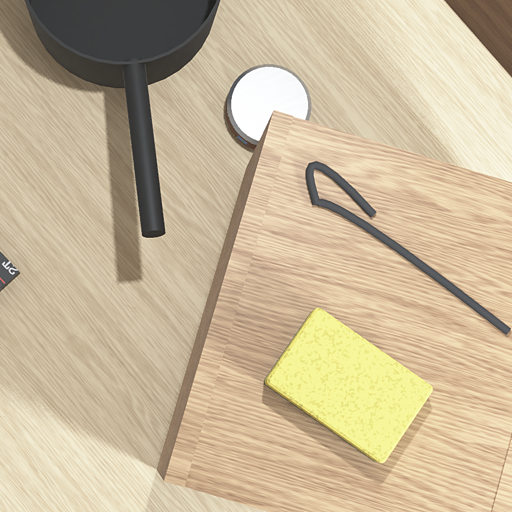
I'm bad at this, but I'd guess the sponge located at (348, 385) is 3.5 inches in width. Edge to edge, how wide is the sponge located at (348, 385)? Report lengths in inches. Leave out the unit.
2.9
